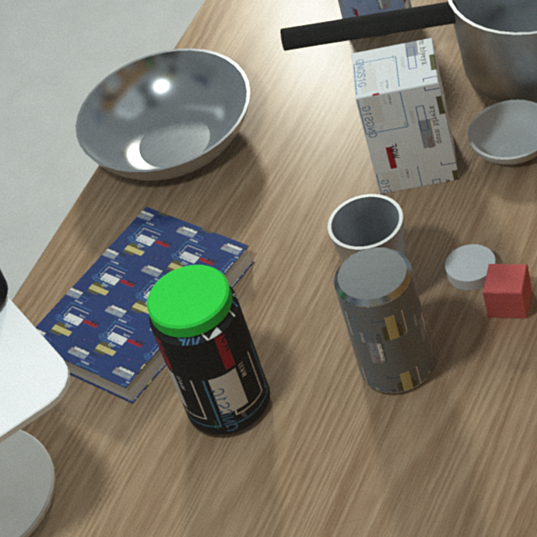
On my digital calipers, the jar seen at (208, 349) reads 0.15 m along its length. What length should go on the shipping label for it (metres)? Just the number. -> 0.15
